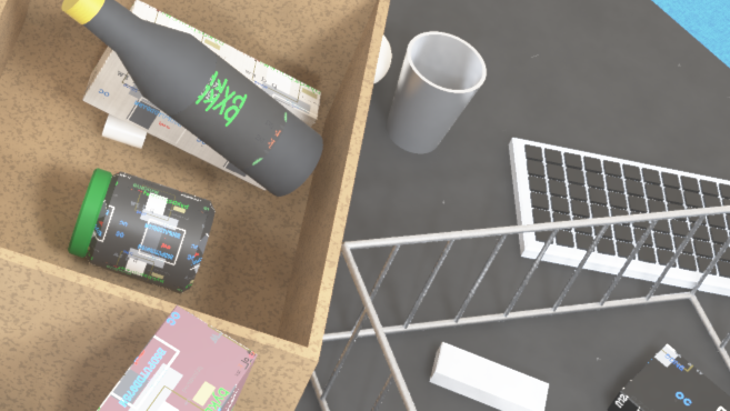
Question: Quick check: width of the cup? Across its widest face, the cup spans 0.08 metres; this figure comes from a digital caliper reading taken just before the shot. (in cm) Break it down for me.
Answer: Actual size = 8.0 cm (your figure)
So the width is 8.0 cm.
